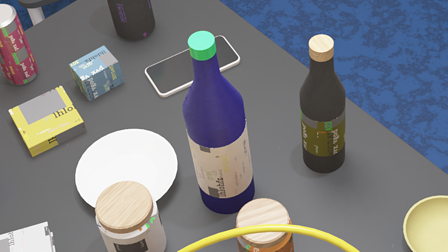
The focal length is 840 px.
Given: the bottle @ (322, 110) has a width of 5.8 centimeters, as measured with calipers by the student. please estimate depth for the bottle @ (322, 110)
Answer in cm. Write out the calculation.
Actual span = 5.8 cm (given)
Edge pixels: (299, 104), (345, 104)
Span in the image = 345 - 299 = 46 px
Depth = focal length * actual span / span in the image = 840 * 5.8 / 46 = 105.9 cm
